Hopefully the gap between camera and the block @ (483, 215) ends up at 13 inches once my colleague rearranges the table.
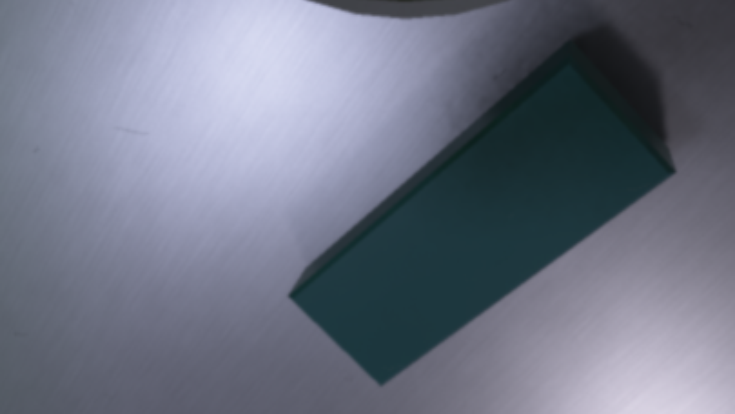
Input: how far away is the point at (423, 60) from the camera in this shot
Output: Depth: 7 inches.
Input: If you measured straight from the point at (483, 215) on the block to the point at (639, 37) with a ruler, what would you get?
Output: That's roughly 1.9 inches.
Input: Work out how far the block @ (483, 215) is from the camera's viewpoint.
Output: It's about 6.7 inches away.
